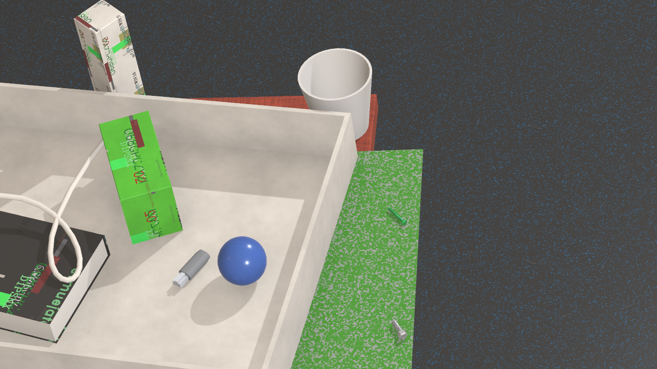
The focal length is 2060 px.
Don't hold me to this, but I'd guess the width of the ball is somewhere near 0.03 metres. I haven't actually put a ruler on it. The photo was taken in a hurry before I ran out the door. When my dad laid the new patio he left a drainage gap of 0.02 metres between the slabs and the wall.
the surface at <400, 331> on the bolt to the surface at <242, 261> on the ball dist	0.2 metres
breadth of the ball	0.06 metres
